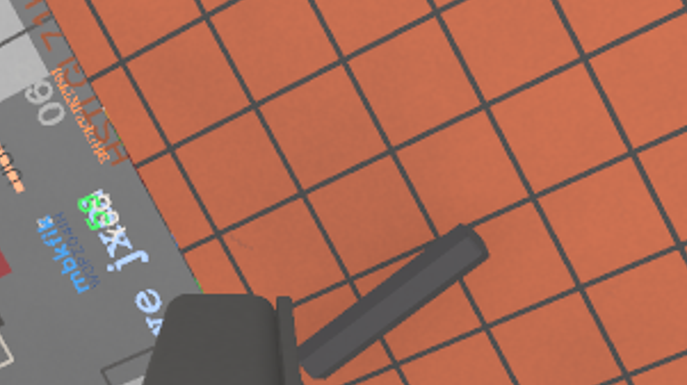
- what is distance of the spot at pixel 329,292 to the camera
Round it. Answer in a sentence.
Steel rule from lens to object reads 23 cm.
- The z-distance from the camera to the spot at pixel 329,292 is 23 cm.
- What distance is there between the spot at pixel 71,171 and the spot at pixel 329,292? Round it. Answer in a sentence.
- The straight-line distance between the spot at pixel 71,171 and the spot at pixel 329,292 is 5 cm.
